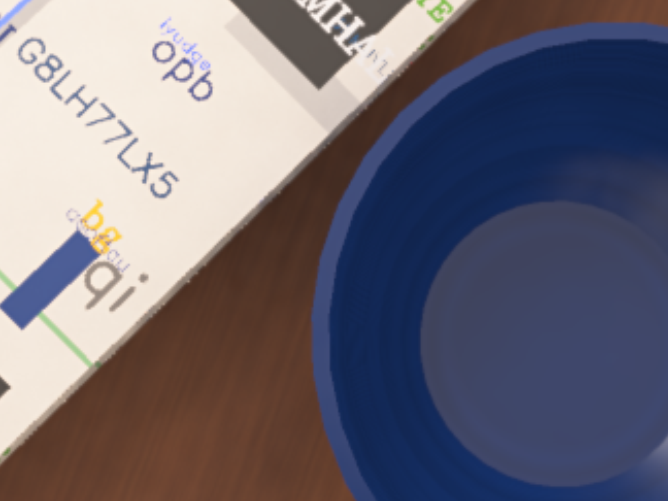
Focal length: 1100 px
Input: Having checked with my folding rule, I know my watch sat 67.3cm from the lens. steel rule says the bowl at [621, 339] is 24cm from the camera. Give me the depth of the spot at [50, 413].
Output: around 22.7cm
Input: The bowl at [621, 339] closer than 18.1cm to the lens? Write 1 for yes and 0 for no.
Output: 0
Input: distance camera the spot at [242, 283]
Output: around 23.6cm
